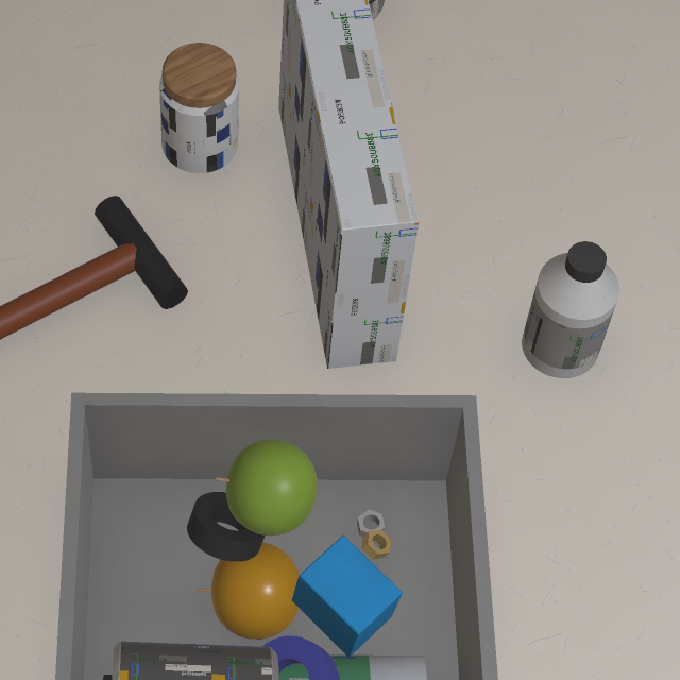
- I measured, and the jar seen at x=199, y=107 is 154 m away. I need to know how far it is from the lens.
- It looks closer to 154 centimeters, so I'd double-check that 154 m.
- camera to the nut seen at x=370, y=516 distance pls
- 143 centimeters.
